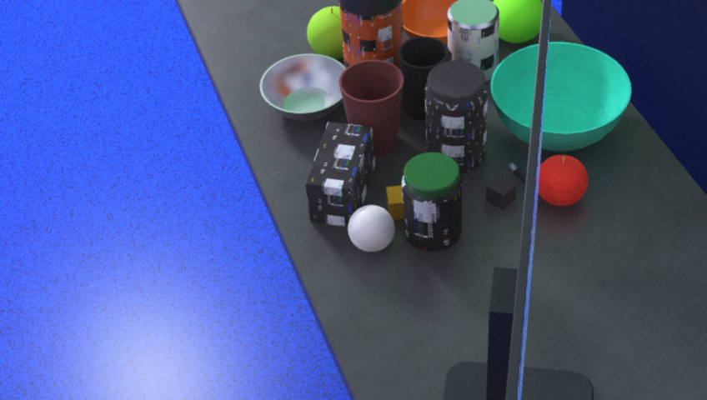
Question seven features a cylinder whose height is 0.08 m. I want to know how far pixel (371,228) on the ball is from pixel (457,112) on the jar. Measured in 3D, the distance from pixel (371,228) on the ball to pixel (457,112) on the jar is 0.19 m.
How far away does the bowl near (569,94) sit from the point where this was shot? The bowl near (569,94) has a depth from the camera of 1.72 m.
